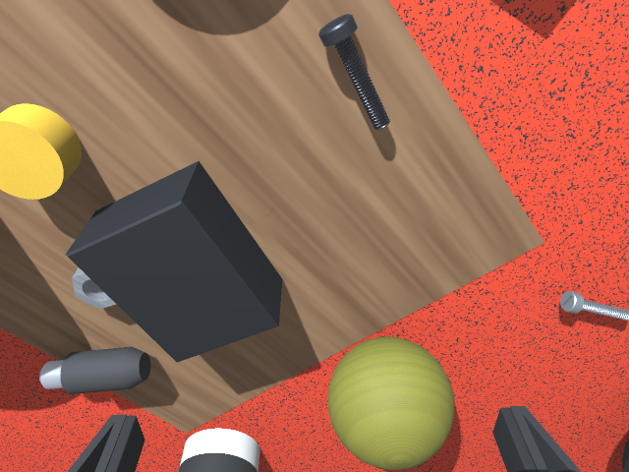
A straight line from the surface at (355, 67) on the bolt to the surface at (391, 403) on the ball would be 5 inches long.
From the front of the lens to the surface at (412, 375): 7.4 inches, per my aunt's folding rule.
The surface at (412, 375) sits 7.4 inches from the camera.
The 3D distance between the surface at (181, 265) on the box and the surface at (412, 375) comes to 4 inches.
